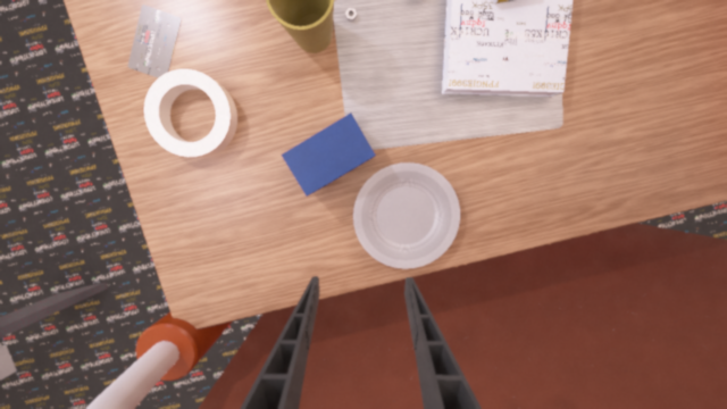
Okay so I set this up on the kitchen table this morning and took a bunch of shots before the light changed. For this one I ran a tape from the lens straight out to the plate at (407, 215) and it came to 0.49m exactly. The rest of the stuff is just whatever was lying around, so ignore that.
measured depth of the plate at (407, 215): 0.49m
